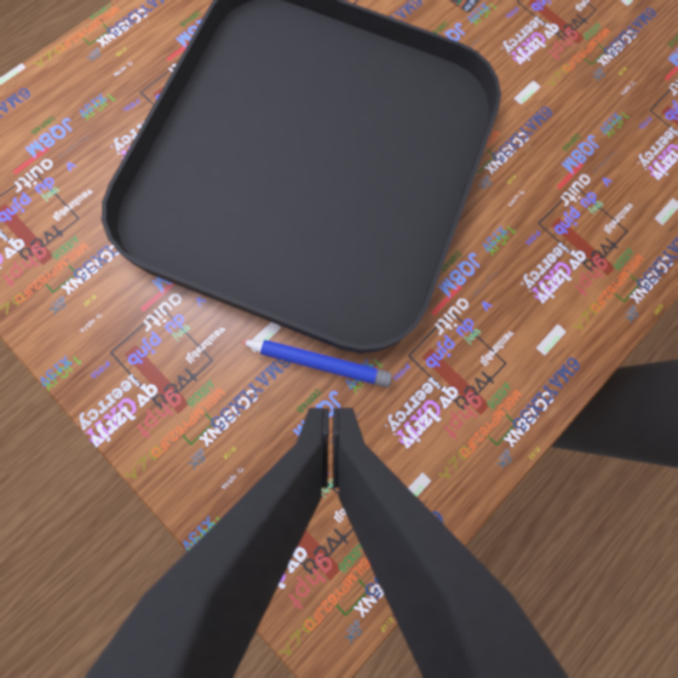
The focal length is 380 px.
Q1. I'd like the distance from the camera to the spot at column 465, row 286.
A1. 0.3 m

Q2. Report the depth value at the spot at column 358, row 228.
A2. 0.302 m

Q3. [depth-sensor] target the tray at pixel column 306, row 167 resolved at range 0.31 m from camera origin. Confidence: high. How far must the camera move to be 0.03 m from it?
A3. 0.28 m

